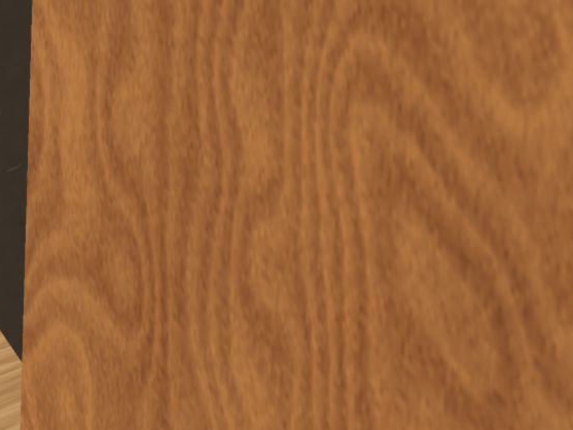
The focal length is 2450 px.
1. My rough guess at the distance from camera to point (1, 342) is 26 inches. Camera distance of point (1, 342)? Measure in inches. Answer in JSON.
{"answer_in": 27.5}
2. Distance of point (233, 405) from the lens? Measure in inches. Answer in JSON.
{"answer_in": 12.6}
